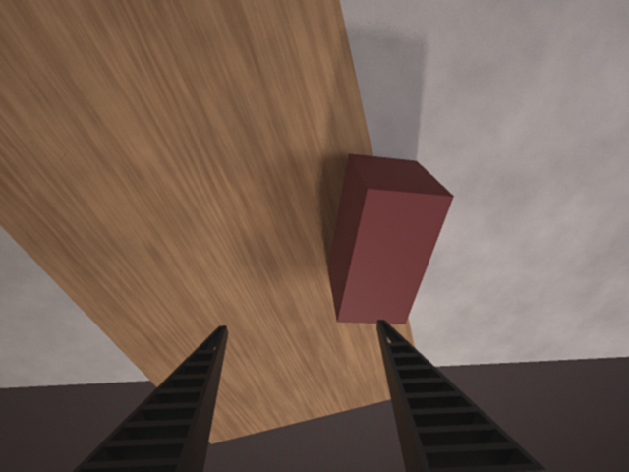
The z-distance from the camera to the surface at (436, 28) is 19.3 centimetres.
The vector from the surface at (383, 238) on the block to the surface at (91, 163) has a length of 19.8 centimetres.
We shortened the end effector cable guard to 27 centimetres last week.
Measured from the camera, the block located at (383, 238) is 19.4 centimetres away.
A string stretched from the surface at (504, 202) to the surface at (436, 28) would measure 14 centimetres.
